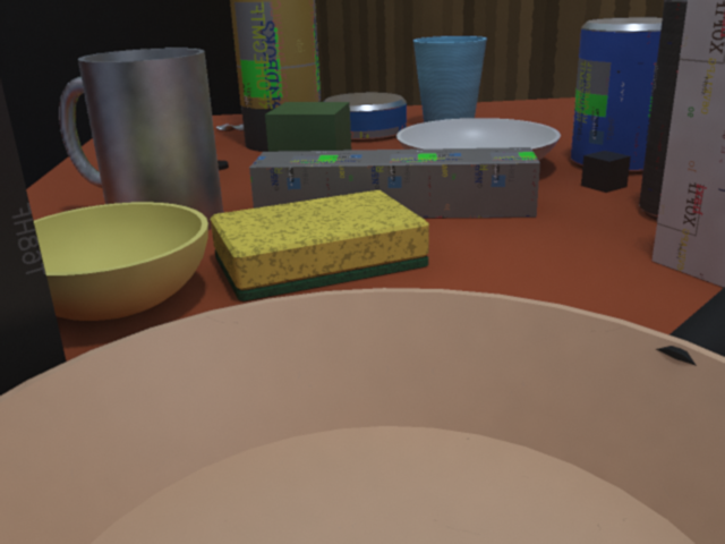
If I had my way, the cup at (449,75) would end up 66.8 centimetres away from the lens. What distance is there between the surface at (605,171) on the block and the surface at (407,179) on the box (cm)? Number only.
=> 15
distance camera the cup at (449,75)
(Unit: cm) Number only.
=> 67.3
